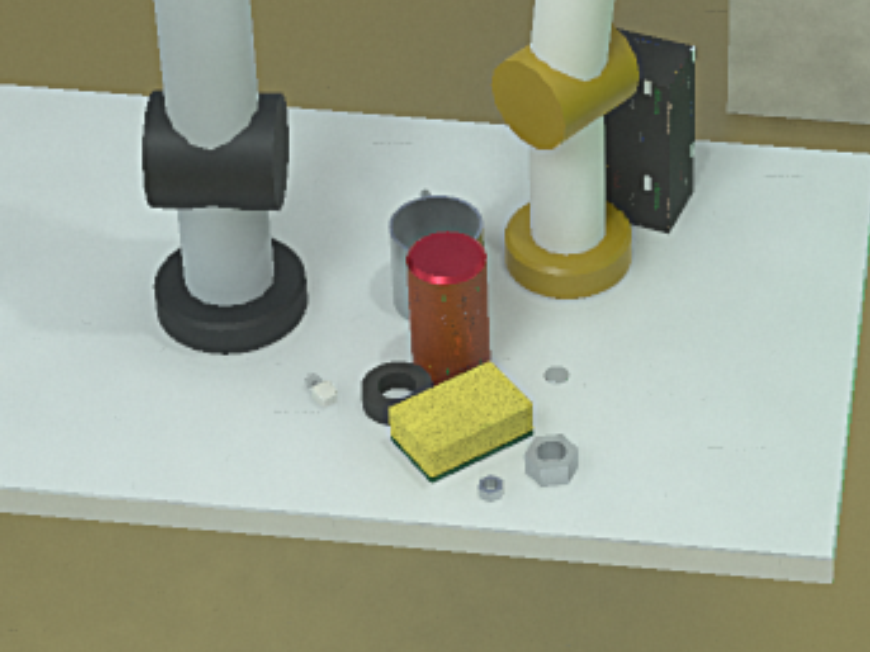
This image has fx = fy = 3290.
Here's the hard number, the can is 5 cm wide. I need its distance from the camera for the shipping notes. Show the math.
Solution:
Real size = 5.0 cm (from the question)
Endpoints: (408, 309), (487, 305)
Apparent size = sqrt((487 - 408)^2 + (309 - 305)^2) = 79 px
Depth = focal length * real size / apparent size = 3290 * 5.0 / 79 = 208.2 cm
